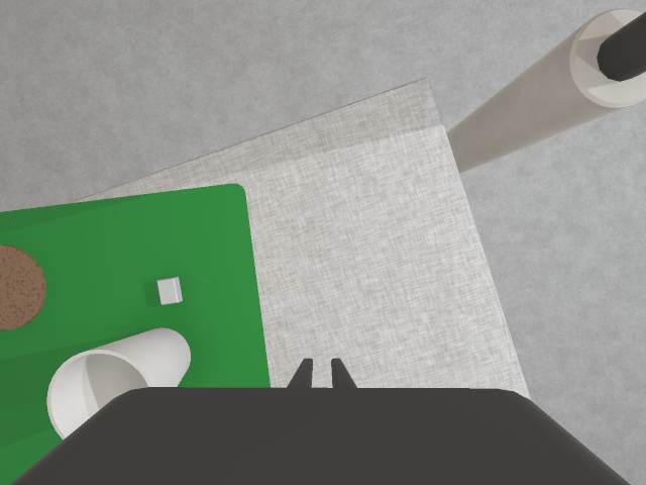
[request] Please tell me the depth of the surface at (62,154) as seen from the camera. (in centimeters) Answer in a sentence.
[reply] It's 120.1 cm away.
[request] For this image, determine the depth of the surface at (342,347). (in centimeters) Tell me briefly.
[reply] 34.3 cm, roughly.
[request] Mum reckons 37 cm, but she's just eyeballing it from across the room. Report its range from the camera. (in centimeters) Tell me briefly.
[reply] Approximately 34.3 cm.
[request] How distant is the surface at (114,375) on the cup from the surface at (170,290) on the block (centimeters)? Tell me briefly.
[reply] 9.2 cm or so.
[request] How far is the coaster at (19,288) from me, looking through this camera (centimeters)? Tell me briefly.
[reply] Roughly 34.1 cm.
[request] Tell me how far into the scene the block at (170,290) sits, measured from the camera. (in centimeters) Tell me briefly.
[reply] Roughly 33.1 cm from the viewpoint.
